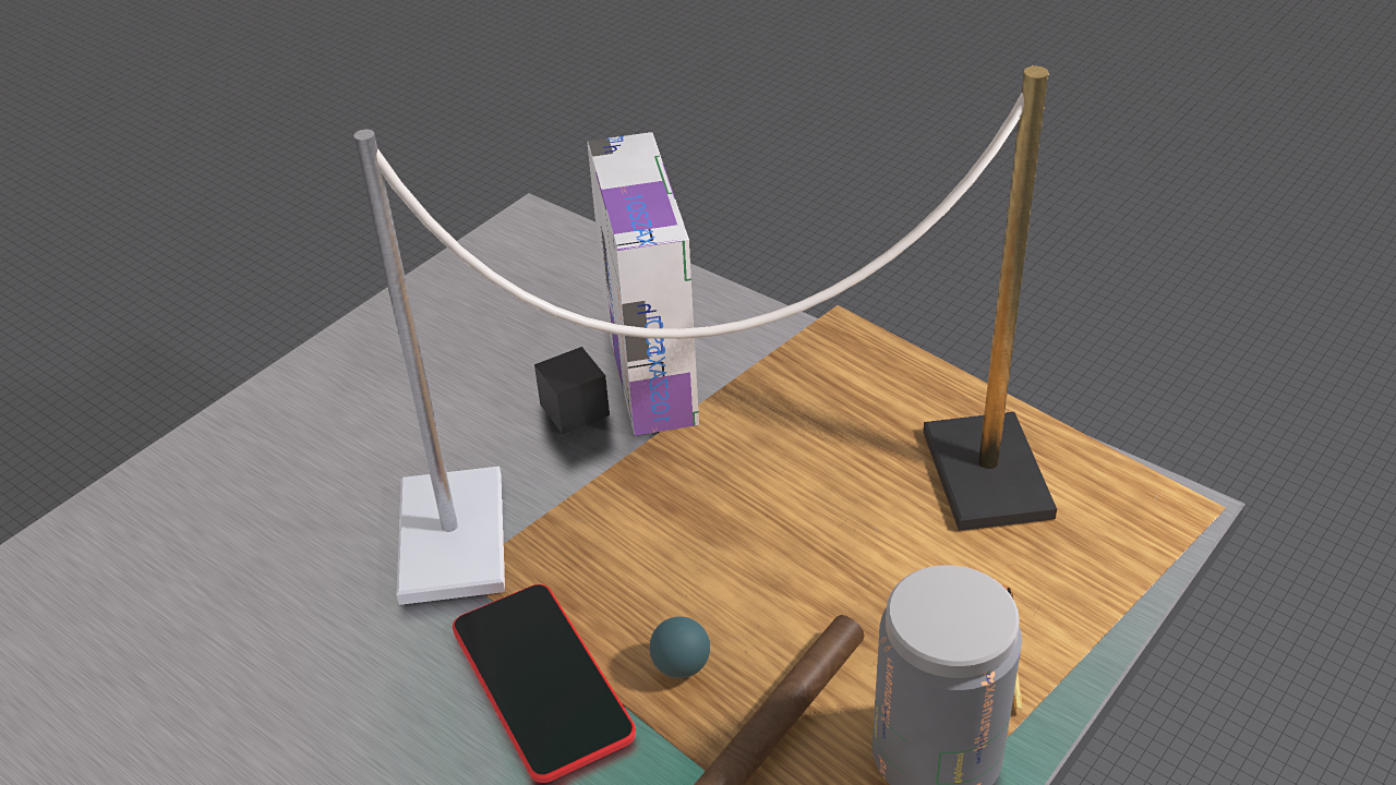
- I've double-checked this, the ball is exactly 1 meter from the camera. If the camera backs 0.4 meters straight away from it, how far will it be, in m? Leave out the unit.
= 1.4
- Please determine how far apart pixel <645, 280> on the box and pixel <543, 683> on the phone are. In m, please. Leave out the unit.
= 0.31
